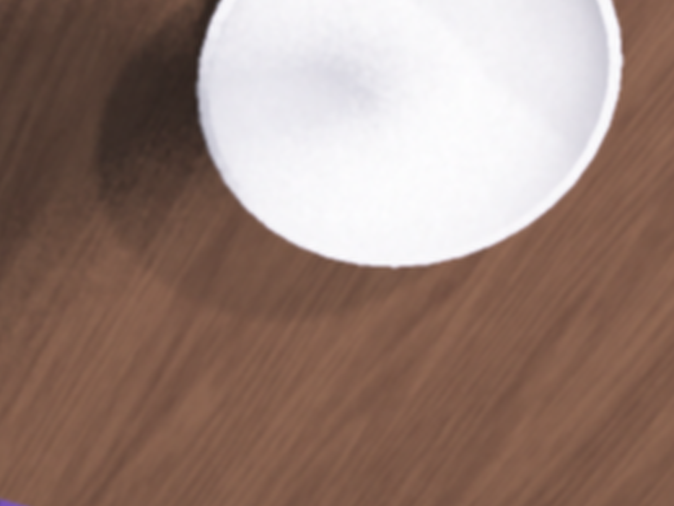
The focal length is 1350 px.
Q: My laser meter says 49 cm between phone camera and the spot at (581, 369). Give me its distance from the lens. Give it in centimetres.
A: 49 cm.
